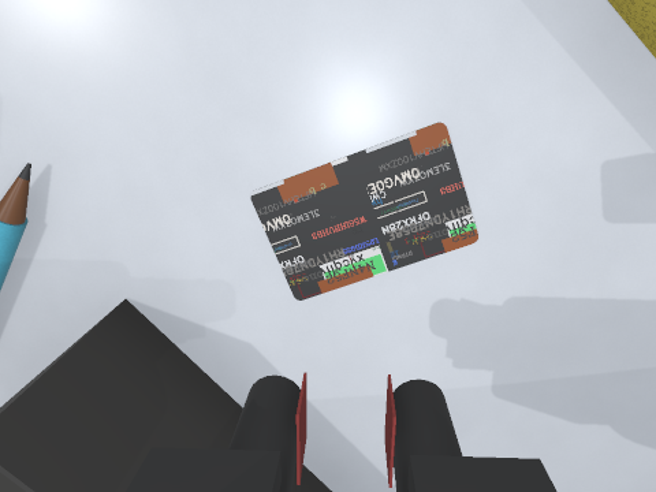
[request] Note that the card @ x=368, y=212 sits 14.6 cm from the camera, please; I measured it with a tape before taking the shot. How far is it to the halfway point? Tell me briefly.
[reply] Going by the figure you gave, it's 7.3 cm.
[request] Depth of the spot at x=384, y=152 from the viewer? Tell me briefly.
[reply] 14 cm from the camera.
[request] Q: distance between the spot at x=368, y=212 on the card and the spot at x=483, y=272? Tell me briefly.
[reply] It comes to 4.3 cm.
